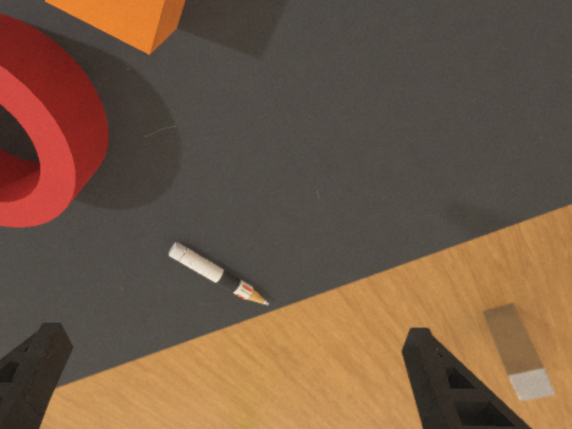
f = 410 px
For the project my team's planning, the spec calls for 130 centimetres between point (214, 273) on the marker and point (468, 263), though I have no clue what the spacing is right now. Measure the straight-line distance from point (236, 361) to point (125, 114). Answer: 176.3 centimetres
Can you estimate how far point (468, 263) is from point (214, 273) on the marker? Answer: 127.9 centimetres
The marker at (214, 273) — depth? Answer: 32.2 centimetres
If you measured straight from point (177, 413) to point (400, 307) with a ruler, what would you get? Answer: 144.9 centimetres
